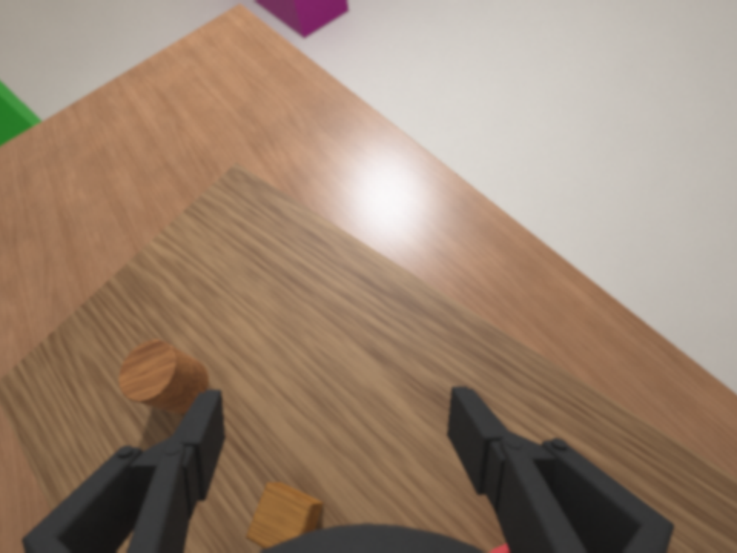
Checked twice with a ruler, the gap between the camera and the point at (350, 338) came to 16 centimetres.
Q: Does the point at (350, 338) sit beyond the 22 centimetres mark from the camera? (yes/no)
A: No
